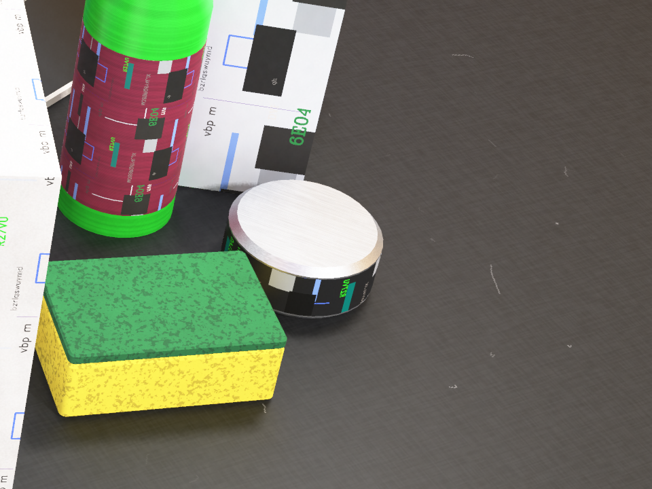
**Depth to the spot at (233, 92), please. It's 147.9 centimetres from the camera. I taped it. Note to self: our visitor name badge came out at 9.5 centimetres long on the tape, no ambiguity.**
The camera is 147.9 centimetres from the spot at (233, 92).

